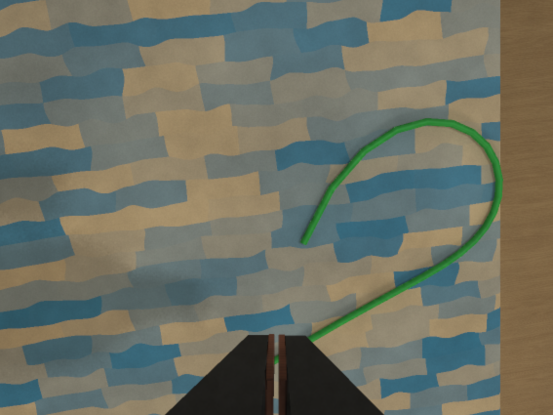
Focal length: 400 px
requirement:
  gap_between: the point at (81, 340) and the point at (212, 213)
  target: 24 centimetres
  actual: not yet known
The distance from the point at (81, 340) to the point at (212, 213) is 12.6 centimetres.
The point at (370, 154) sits 26.8 centimetres from the camera.
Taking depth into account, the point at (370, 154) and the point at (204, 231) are 12.1 centimetres apart.
